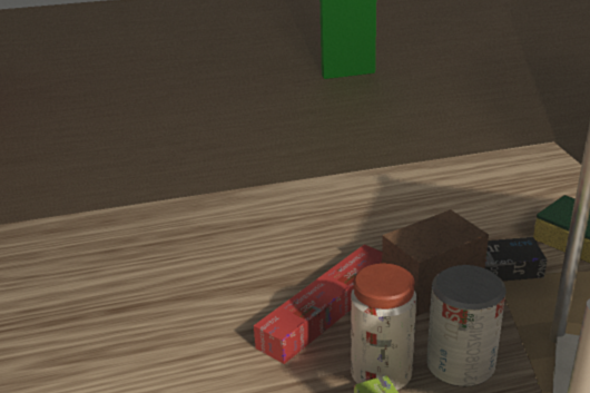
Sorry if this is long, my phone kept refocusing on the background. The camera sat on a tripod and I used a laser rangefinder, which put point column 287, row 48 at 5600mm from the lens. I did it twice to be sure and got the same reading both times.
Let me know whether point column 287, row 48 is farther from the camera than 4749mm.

yes

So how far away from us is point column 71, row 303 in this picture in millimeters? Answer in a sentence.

The distance between the lens and point column 71, row 303 is 1284mm.

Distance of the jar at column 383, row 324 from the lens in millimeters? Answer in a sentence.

Measured from the camera, the jar at column 383, row 324 is 996mm away.

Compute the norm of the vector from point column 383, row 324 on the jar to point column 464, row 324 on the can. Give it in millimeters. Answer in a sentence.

The straight-line distance between point column 383, row 324 on the jar and point column 464, row 324 on the can is 111mm.

